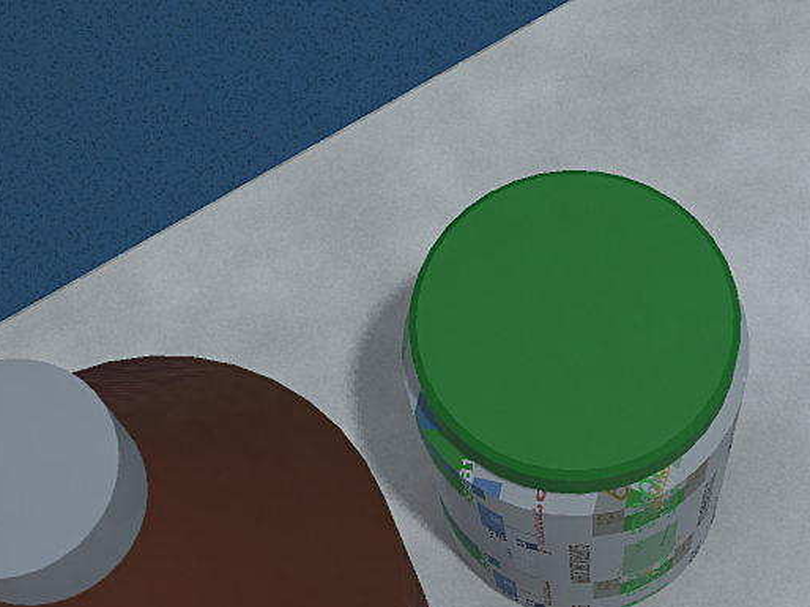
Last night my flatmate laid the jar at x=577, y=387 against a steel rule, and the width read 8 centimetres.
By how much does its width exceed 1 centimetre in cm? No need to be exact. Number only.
7
